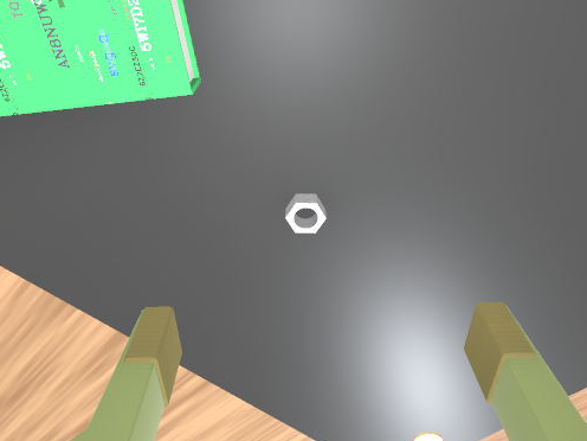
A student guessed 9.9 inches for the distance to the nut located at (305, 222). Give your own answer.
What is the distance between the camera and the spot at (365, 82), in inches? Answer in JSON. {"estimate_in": 6.9}
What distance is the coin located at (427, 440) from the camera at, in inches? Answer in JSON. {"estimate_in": 11.9}
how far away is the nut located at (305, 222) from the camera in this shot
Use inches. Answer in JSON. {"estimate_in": 8.1}
